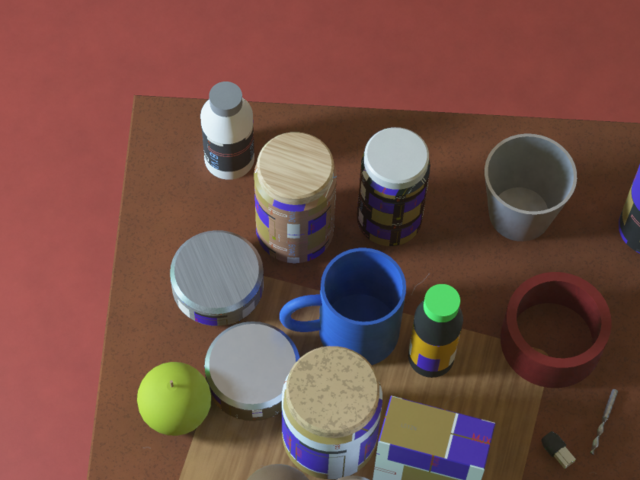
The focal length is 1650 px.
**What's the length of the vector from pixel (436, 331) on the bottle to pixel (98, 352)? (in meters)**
0.96 m

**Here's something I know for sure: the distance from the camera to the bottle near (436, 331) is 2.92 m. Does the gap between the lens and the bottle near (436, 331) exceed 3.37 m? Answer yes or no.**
No

